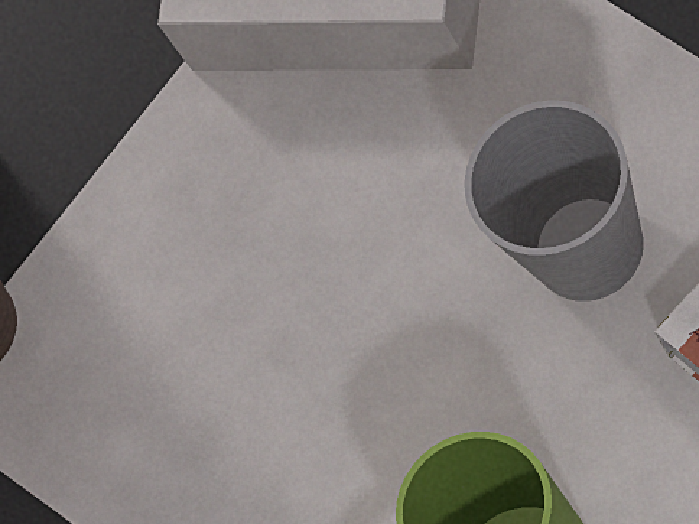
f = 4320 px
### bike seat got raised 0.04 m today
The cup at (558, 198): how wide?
0.07 m

